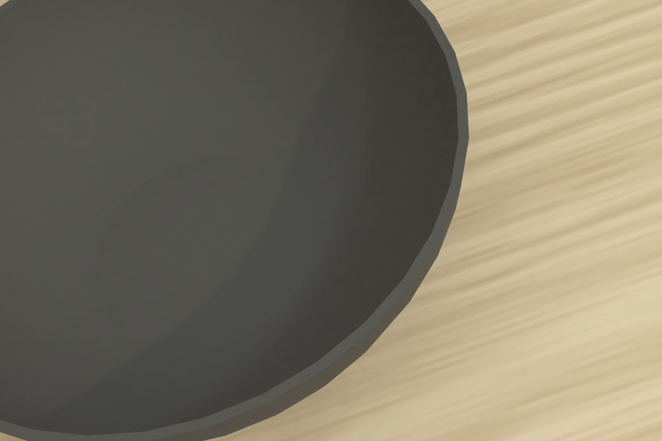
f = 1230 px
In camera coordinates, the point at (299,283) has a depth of 398 mm.
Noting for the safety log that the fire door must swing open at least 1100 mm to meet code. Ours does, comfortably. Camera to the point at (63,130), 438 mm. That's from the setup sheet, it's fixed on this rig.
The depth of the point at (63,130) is 438 mm.
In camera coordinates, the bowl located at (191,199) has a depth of 427 mm.
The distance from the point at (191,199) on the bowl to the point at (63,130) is 55 mm.
